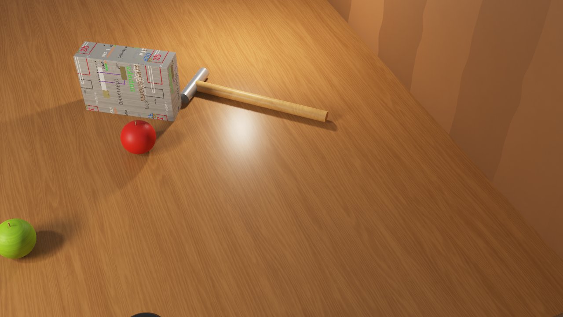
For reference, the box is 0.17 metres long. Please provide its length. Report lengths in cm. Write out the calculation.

True size ≈ 17.0 cm (from the question)
So the length is 17.0 cm.
